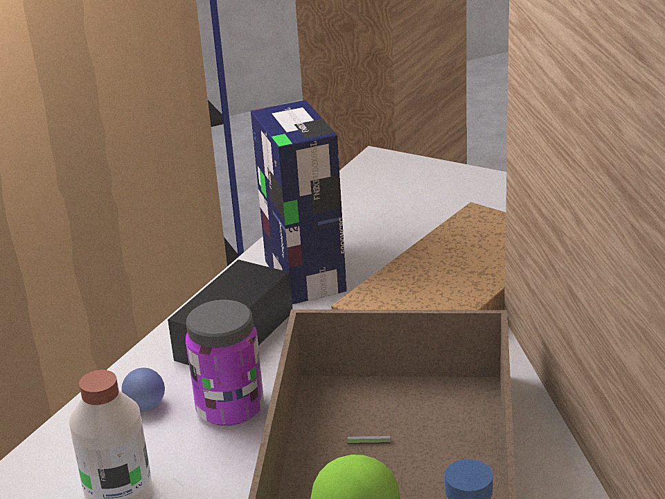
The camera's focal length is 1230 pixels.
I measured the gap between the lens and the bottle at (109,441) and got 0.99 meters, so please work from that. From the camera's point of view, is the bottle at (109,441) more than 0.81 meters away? yes
